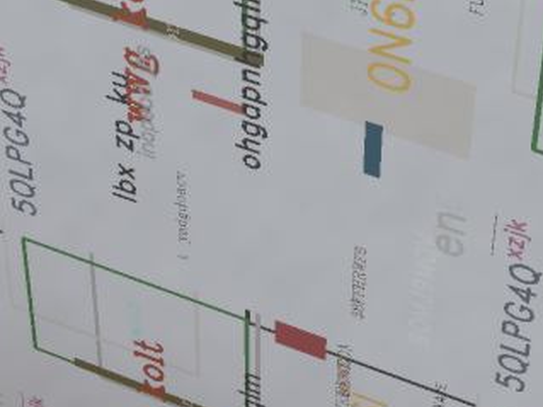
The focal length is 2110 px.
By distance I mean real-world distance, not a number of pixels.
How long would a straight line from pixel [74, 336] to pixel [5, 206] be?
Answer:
38 millimetres
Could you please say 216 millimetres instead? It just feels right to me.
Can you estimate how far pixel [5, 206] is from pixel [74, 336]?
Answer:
38 millimetres
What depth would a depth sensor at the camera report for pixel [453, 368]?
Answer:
420 millimetres
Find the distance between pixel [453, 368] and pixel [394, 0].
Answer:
91 millimetres
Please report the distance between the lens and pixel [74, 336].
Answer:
472 millimetres
